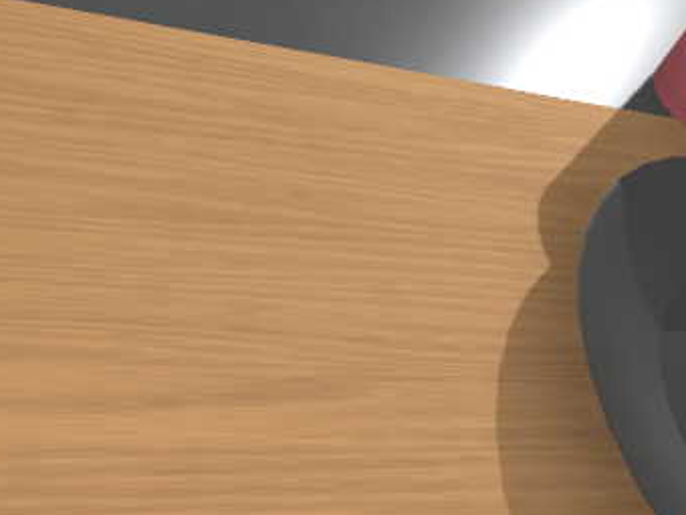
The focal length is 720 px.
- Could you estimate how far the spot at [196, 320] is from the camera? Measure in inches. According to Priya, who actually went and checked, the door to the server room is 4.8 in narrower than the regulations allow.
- 8.8 in
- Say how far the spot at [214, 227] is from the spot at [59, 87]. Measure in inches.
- 2.9 in
